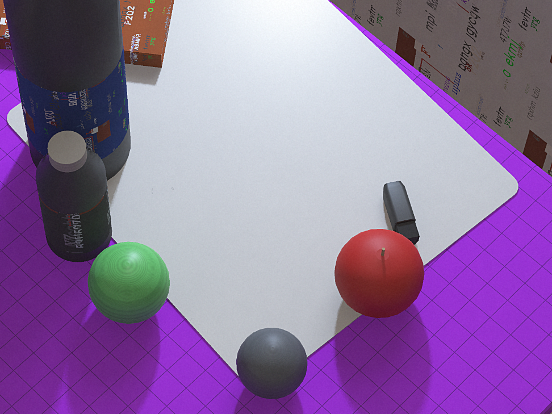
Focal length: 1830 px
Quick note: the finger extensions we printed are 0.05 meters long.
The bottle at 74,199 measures 0.05 meters across.
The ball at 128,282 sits 1.45 meters from the camera.
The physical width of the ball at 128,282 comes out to 0.07 meters.
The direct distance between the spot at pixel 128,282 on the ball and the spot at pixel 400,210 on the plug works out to 0.24 meters.
